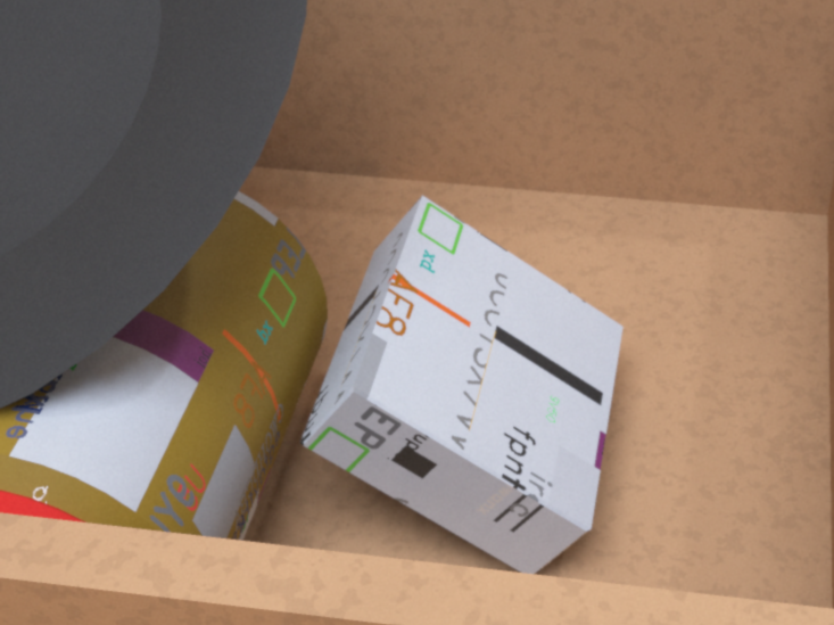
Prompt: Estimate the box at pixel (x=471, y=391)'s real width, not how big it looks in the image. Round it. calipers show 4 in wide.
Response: 4 in

